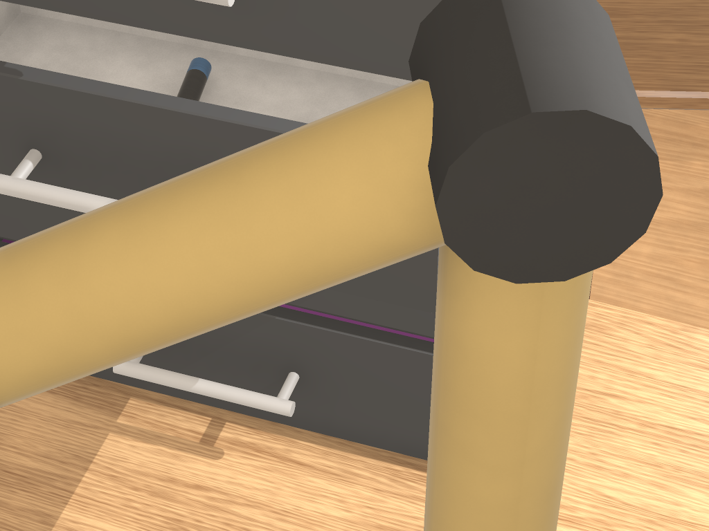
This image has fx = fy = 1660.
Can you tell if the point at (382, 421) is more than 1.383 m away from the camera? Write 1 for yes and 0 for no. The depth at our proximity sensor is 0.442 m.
0

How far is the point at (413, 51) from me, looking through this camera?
~0.69 m

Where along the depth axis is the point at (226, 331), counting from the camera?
~1.16 m

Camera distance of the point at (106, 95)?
~0.908 m

